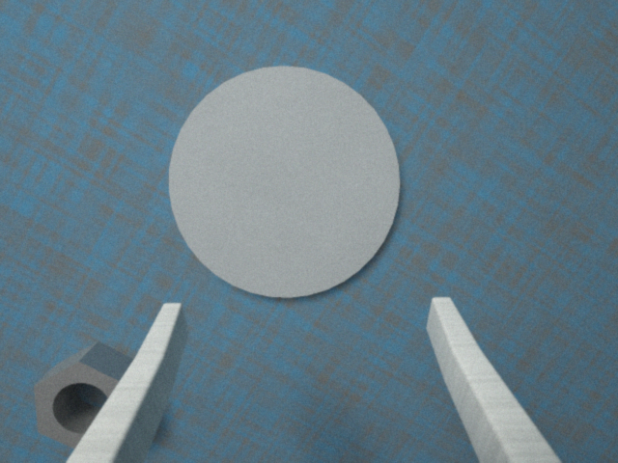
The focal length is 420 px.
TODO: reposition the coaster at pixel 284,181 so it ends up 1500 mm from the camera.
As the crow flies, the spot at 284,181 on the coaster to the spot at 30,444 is 180 mm.
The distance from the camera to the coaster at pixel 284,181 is 190 mm.
